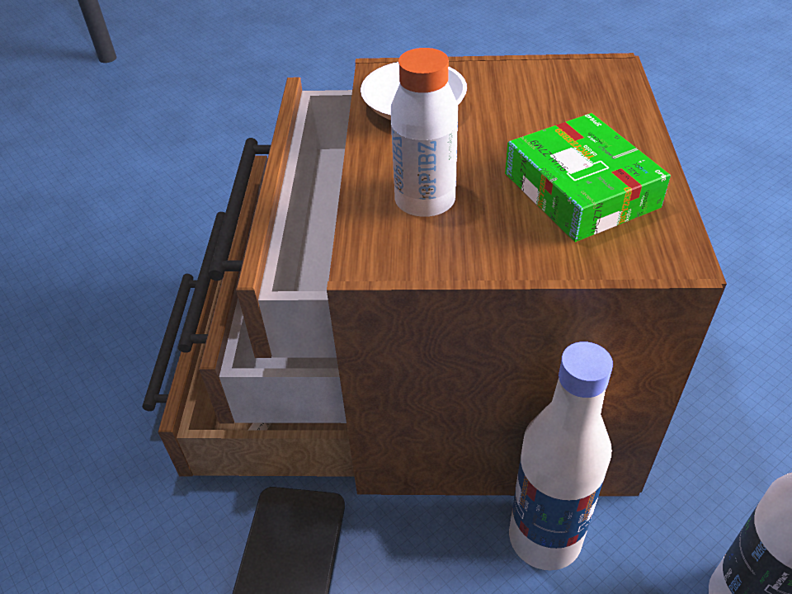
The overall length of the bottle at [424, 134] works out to 110 millimeters.
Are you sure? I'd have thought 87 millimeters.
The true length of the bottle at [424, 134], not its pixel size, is 110 millimeters.
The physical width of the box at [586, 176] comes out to 89 millimeters.
